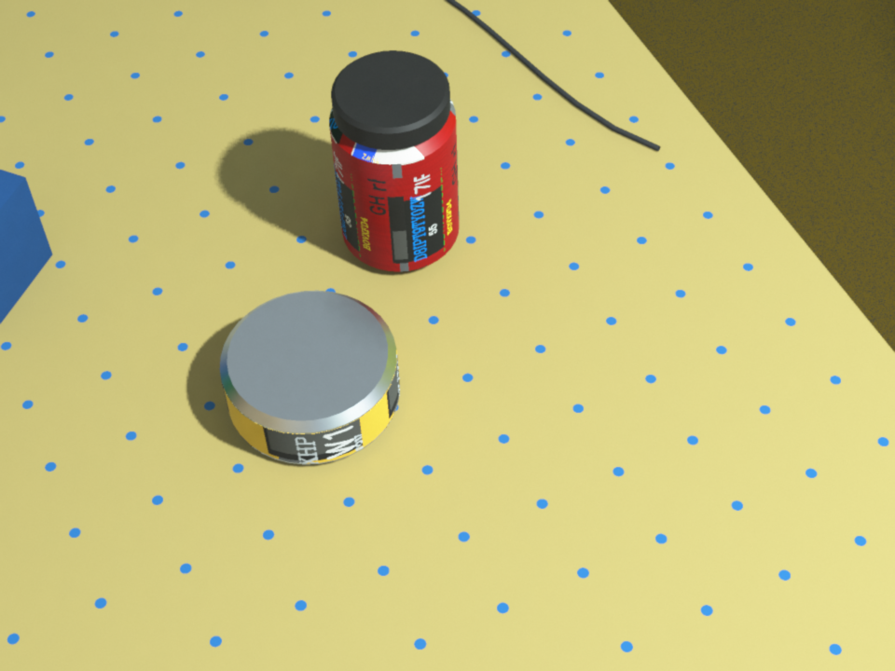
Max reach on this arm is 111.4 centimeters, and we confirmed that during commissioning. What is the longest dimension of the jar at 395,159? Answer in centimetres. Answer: 11.5 cm.
